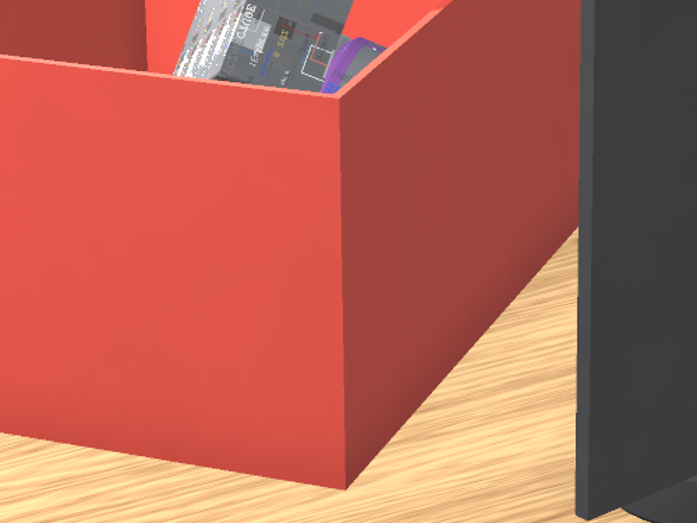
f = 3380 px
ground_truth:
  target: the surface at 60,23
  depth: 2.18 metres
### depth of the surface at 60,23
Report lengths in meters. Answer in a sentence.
Seen from the camera, the surface at 60,23 lies at a depth of 2.18 metres.

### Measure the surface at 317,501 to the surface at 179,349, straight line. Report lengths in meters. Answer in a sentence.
As the crow flies, the surface at 317,501 to the surface at 179,349 is 0.12 metres.

